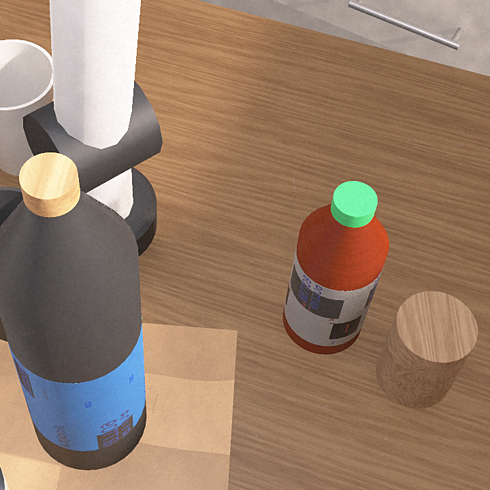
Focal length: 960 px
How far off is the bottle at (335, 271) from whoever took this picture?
0.681 m.
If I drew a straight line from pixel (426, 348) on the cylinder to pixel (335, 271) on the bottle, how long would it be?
0.089 m.
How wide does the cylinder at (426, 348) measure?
0.058 m.
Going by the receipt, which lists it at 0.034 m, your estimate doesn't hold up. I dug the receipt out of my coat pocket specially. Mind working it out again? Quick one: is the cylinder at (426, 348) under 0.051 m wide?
Yes.
